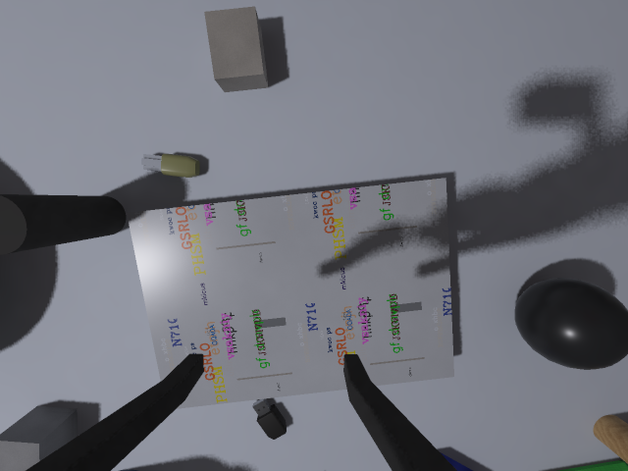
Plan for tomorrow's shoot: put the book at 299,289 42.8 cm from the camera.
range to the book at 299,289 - 20.8 cm
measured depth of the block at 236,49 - 18.6 cm
